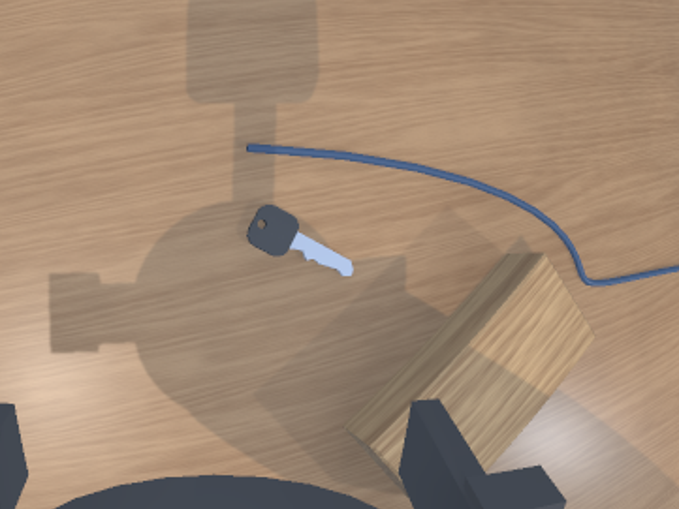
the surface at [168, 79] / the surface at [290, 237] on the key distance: 8.5 cm
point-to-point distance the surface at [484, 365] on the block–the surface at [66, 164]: 19.6 cm
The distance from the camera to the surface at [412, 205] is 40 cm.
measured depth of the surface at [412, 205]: 40 cm
